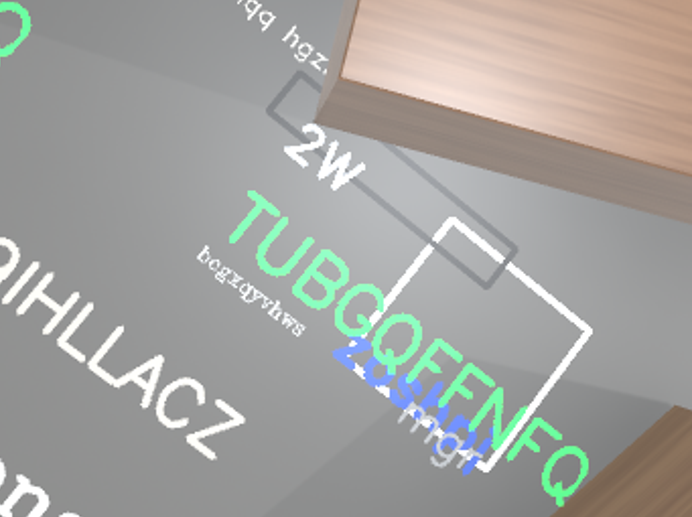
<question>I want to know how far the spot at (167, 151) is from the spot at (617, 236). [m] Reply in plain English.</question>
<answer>~0.124 meters</answer>
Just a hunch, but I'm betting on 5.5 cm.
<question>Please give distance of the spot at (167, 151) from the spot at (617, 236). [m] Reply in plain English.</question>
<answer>Approximately 0.124 meters.</answer>
